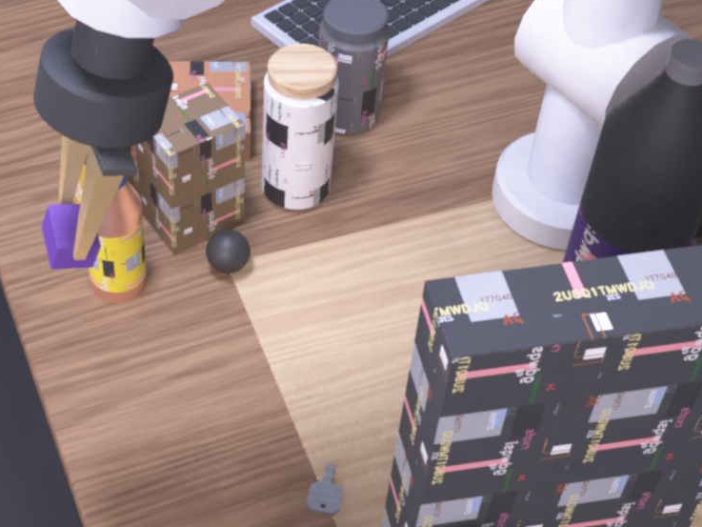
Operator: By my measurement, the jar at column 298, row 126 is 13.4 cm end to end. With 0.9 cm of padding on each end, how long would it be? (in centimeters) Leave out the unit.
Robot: 15.2
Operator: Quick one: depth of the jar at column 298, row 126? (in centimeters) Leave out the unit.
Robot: 97.7
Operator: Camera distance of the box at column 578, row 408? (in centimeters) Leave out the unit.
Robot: 68
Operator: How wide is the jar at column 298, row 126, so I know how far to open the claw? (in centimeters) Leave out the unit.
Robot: 5.4
